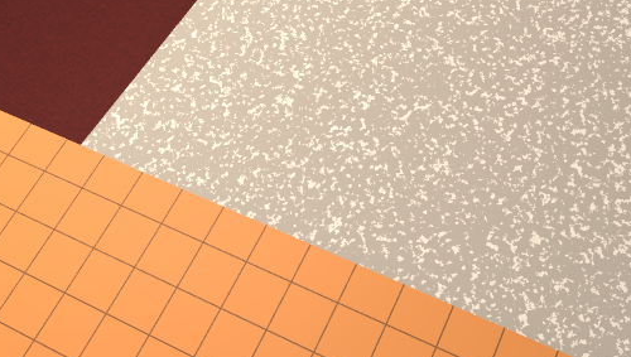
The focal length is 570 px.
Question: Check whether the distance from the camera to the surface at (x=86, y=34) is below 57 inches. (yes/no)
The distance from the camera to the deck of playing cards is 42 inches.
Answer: No.

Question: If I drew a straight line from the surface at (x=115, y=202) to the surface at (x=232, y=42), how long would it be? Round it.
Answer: The direct distance between the surface at (x=115, y=202) and the surface at (x=232, y=42) works out to 6 inches.

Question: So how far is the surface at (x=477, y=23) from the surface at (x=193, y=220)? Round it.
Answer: The vector from the surface at (x=477, y=23) to the surface at (x=193, y=220) has a length of 10 inches.

